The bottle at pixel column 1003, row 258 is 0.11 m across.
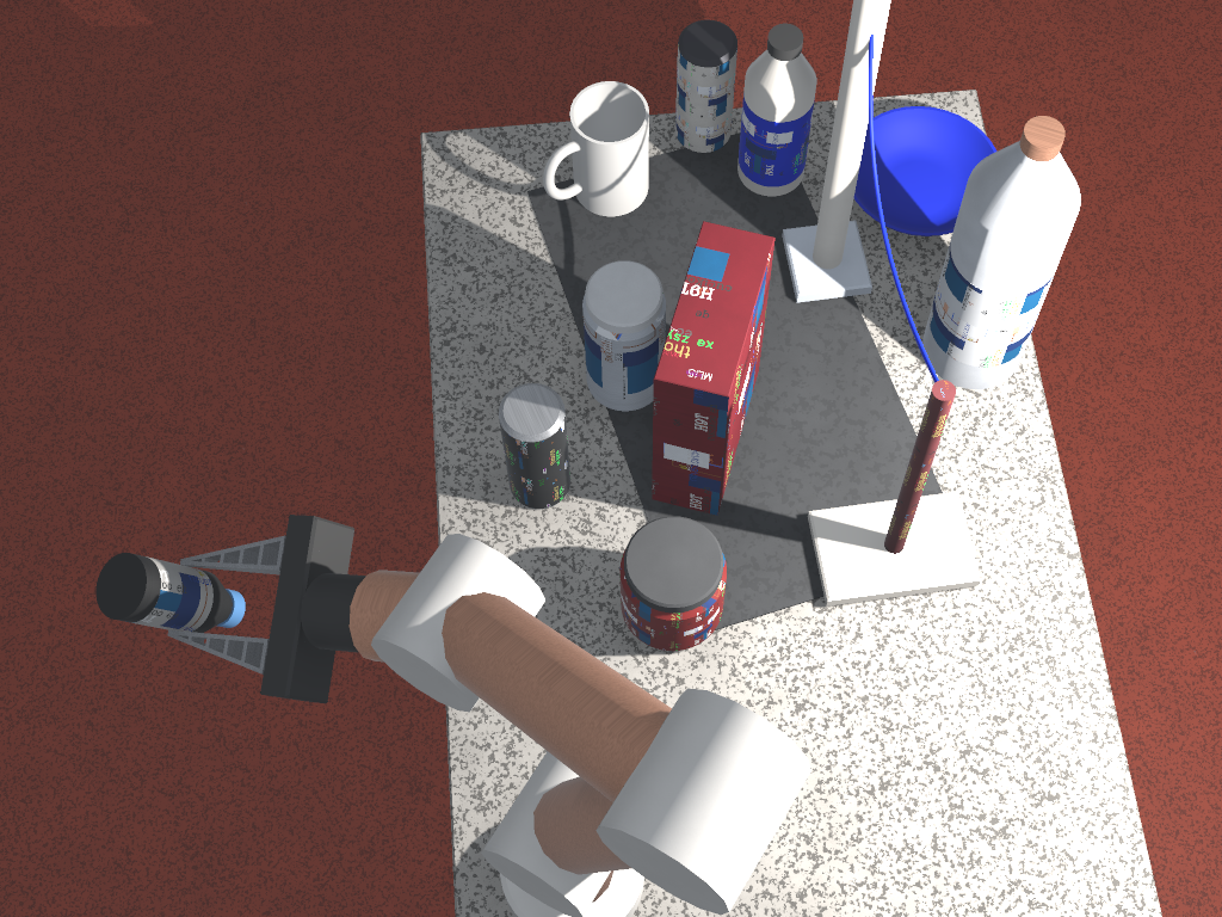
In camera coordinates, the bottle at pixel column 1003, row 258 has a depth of 1.75 m.
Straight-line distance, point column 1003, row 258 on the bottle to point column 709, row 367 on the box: 0.33 m.
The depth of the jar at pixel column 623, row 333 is 1.82 m.
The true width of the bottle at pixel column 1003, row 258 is 0.11 m.
